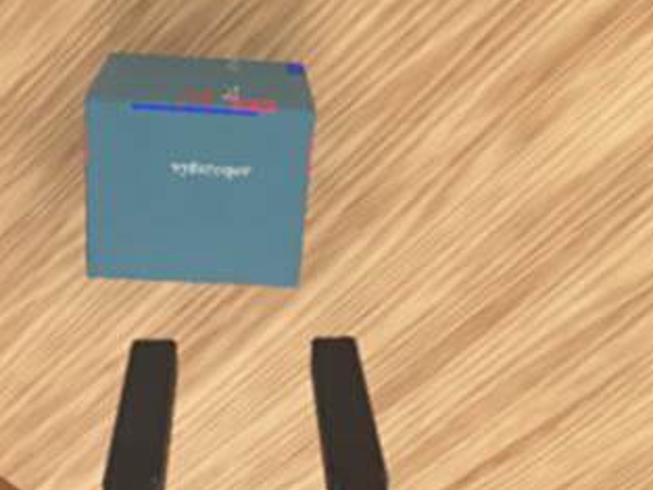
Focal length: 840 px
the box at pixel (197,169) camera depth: 23cm
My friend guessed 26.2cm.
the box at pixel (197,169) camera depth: 23cm
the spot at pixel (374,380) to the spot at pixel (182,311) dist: 7.9cm
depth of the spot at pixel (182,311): 31cm
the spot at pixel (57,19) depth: 25.7cm
